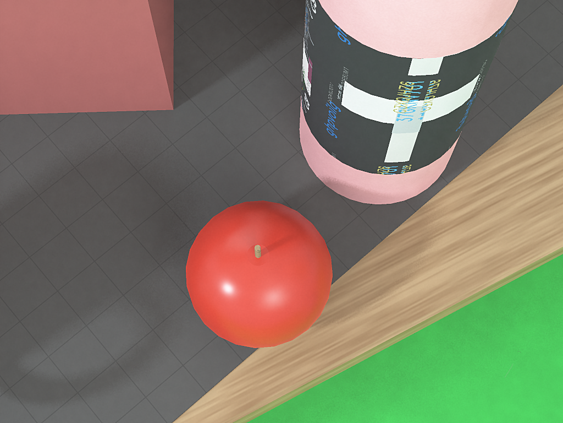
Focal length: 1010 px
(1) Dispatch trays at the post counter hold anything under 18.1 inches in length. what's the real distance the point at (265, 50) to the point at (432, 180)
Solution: 4.2 inches
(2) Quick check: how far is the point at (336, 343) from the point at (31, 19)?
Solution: 7.7 inches
